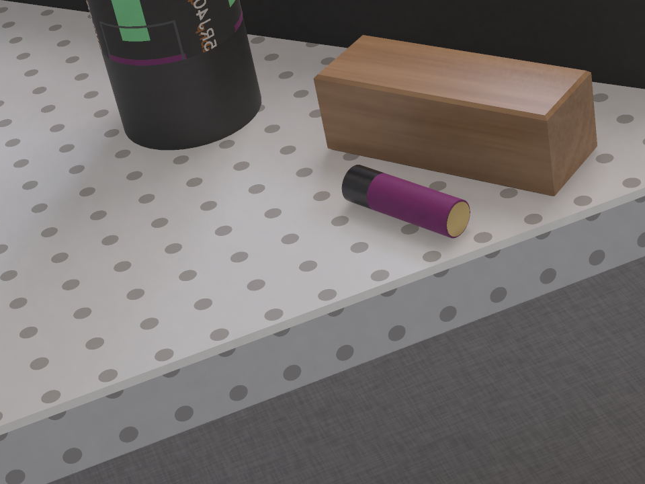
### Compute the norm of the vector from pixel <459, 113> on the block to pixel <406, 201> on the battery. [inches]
1.5

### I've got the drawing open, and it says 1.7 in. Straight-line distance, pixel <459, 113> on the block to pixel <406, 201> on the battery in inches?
1.7

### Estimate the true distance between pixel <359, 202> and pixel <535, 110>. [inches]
3.2

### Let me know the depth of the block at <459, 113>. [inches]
24.1

